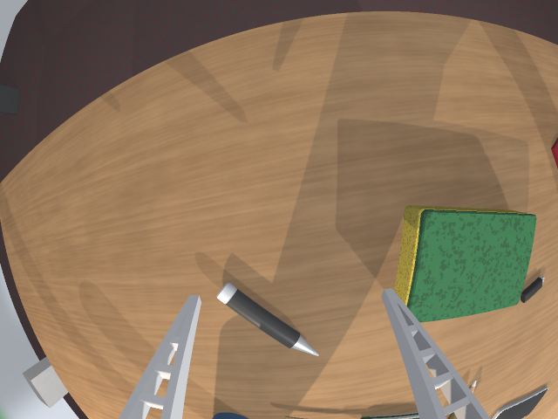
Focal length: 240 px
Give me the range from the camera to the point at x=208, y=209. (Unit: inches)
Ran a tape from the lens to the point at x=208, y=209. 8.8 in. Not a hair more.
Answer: 8.8 in.
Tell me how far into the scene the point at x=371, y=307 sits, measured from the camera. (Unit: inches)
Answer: 8.5 in.
